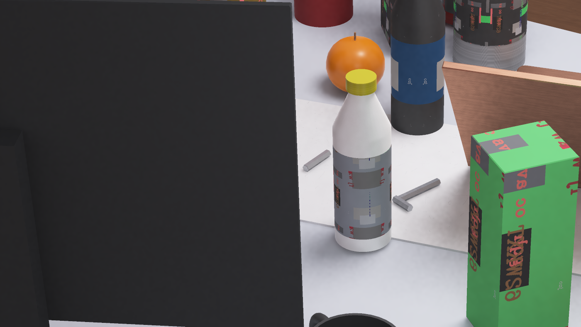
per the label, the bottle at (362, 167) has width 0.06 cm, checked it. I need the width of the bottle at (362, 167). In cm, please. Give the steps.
0.06 cm can't be right, so I'll go by the picture.
Depth ≈ 160.5 cm
Edge pixels: (333, 160), (391, 160)
Size in the image = 391 - 333 = 58 px
Focal length ≈ 1630 px
Physical size = depth * size in the image / focal length = 160.5 * 58 / 1630 = 5.7 cm
